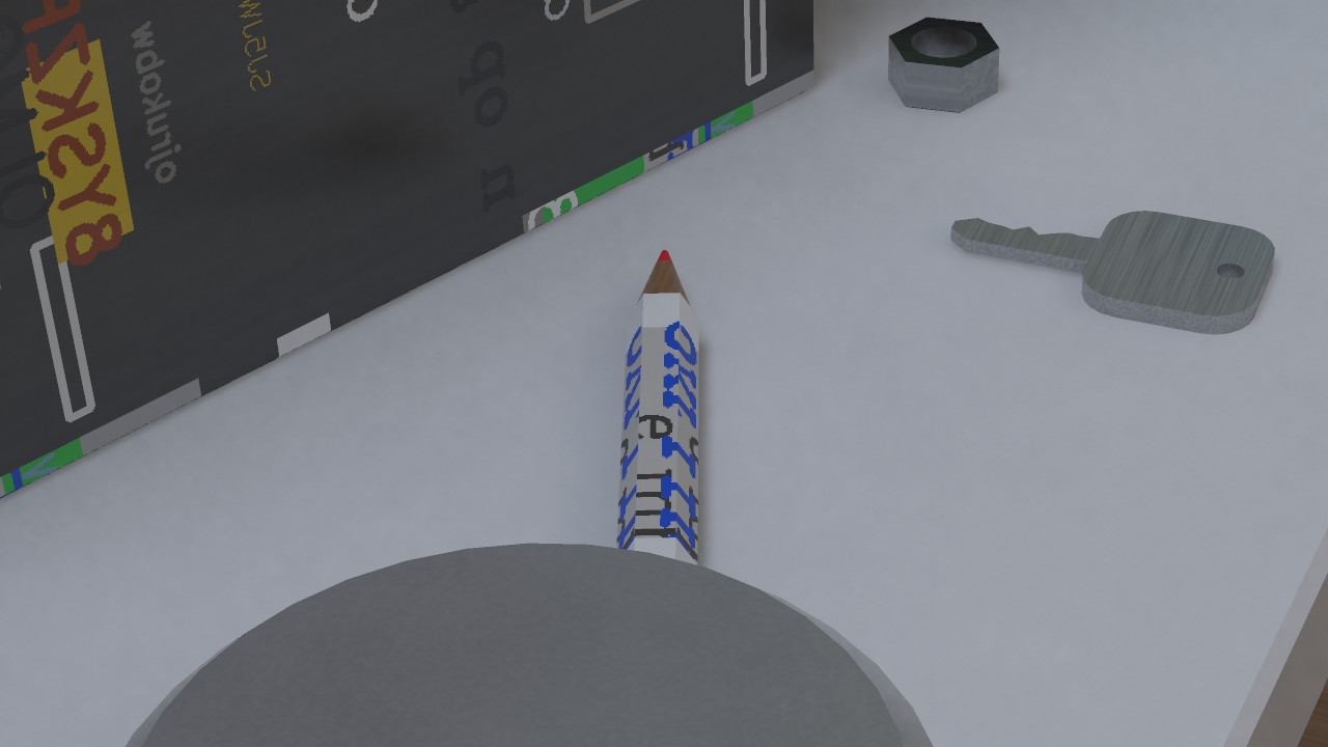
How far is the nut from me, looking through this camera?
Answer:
Approx. 0.427 m
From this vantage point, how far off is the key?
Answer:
Approx. 0.386 m
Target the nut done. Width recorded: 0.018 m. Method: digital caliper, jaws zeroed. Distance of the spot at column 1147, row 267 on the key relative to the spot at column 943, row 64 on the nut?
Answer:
Approx. 0.06 m
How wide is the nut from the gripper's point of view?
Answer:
0.018 m
